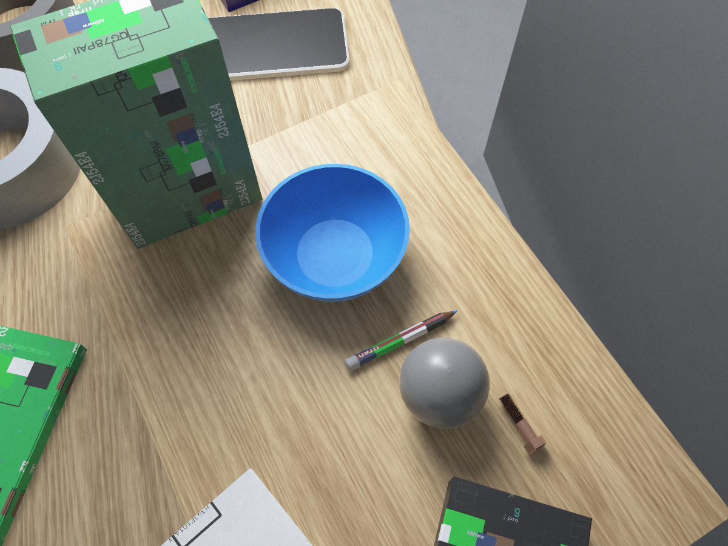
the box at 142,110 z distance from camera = 360 millimetres.
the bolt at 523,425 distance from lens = 405 millimetres.
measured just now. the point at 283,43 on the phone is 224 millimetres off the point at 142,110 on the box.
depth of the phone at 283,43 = 549 millimetres.
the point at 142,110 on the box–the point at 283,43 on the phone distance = 224 millimetres.
